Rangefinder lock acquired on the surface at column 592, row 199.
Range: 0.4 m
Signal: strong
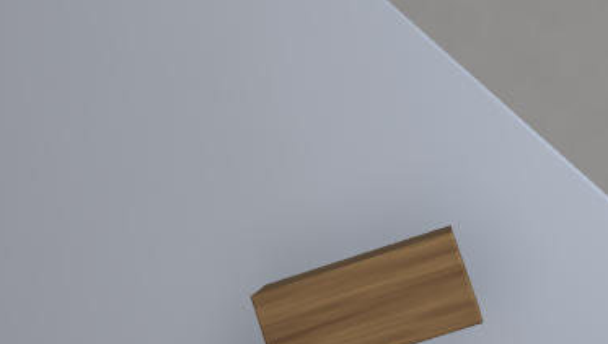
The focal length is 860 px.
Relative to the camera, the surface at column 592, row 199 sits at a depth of 0.4 m.
